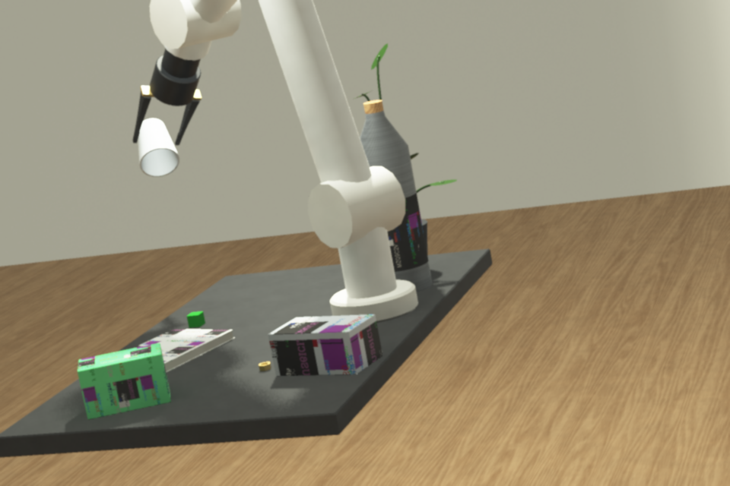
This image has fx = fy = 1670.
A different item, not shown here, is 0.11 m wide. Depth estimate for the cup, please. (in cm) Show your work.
Actual size ≈ 6.1 cm
Endpoints: (138, 148), (173, 146)
Size in the image = √((173 − 138)² + (148 − 146)²) = 35 px
Distance = focal length × actual size / size in the image = 1670 × 6.1 / 35 = 291.1 cm
